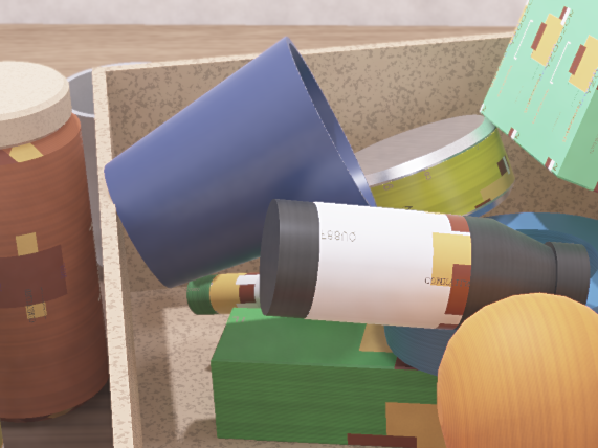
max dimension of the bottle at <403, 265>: 12.6cm
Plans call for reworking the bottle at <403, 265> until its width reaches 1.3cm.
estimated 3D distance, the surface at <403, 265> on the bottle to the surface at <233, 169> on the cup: 8.4cm
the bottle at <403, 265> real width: 4.3cm
